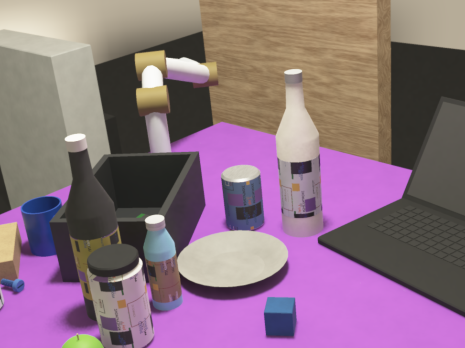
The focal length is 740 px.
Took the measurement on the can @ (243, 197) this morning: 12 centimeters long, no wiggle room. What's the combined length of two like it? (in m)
0.24m
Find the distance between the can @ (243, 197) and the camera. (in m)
Approximately 1.33m
